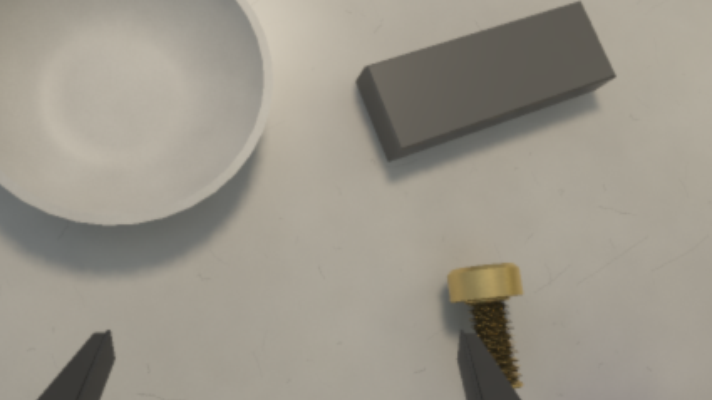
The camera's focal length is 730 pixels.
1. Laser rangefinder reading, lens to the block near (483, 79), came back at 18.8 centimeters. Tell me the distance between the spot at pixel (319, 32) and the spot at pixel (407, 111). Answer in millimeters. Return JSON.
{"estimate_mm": 35}
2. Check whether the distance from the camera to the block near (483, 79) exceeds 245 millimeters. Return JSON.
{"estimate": false}
